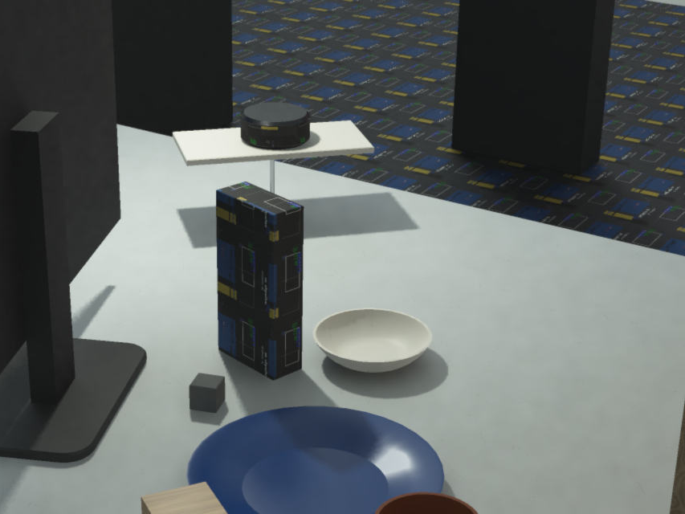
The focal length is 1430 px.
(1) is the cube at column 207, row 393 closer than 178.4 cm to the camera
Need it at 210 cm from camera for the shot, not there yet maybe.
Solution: Yes.
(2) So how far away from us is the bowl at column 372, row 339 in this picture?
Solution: 148.9 cm.
